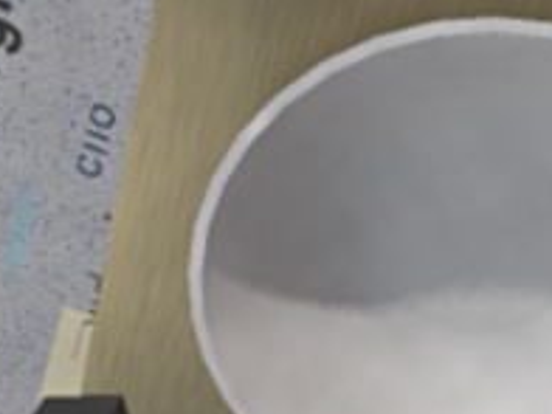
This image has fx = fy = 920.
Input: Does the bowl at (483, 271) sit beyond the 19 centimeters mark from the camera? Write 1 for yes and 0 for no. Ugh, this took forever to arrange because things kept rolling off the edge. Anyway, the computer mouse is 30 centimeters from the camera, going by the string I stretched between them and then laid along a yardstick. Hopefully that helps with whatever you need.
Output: 1
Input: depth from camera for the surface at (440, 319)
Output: 29 centimeters
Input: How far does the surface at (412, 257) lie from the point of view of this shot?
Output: 28 centimeters
